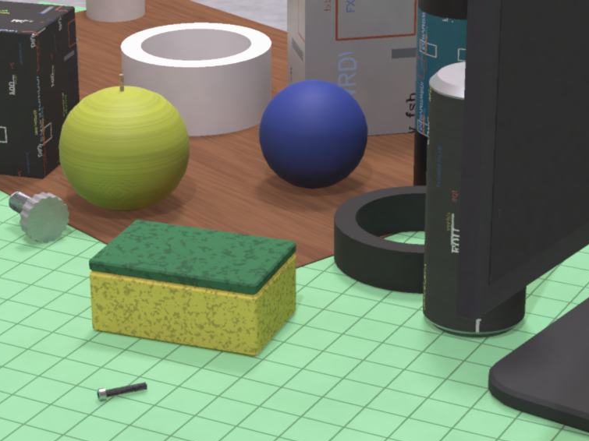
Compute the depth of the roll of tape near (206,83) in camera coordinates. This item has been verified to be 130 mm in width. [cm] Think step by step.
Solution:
True size: about 13.0 cm (as stated)
Opposite edges: (123, 79), (271, 79)
Apparent size = 271 - 123 = 148 px
Focal length: about 1870 px
Depth = focal length * true size / apparent size = 1870 * 13.0 / 148 = 164.3 cm
